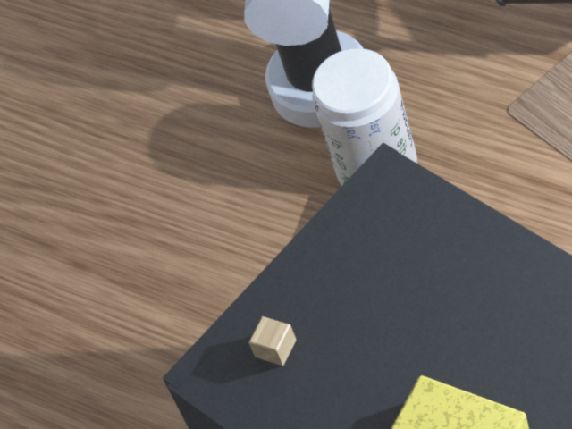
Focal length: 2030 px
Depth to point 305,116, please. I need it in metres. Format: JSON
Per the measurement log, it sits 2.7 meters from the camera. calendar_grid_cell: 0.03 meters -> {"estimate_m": 2.7}
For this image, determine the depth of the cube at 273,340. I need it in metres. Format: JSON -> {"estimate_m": 2.03}
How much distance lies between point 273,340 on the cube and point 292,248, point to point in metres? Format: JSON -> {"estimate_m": 0.13}
